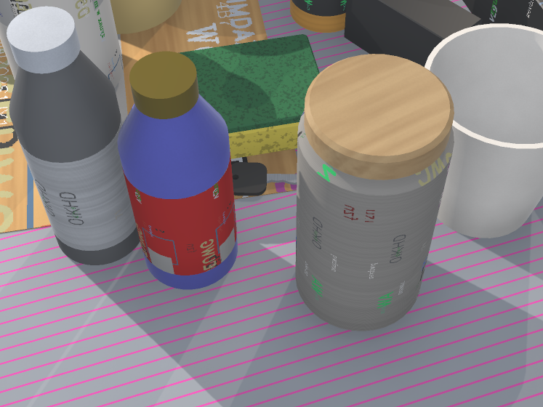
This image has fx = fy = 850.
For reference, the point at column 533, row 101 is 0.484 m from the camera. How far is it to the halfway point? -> 0.242 m
